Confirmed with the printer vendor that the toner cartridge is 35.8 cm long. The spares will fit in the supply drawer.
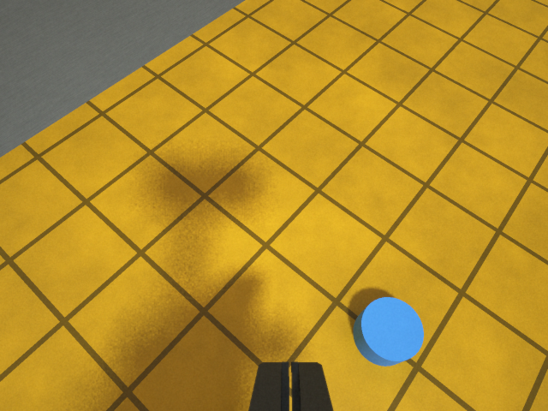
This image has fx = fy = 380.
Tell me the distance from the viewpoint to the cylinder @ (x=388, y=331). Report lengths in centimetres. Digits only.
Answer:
20.6
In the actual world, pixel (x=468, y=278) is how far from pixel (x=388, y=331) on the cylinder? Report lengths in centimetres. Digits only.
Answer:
7.8
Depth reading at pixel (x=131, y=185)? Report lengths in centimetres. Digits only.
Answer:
26.9
